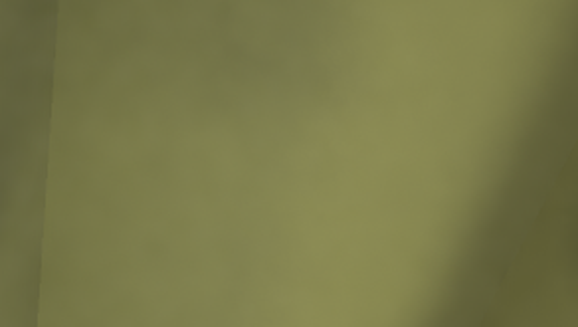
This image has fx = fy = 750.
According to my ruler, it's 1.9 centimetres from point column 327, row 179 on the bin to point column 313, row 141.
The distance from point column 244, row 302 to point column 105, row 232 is 7.1 centimetres.
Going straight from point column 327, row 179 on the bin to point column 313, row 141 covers 1.9 centimetres.
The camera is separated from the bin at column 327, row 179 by 31.4 centimetres.
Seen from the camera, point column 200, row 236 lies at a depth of 33 centimetres.
